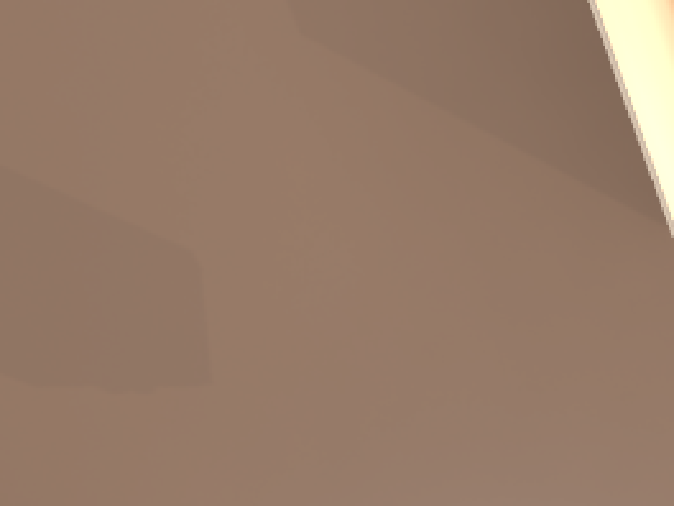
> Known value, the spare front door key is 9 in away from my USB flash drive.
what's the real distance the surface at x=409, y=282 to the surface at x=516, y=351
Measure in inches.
Around 0.6 in.
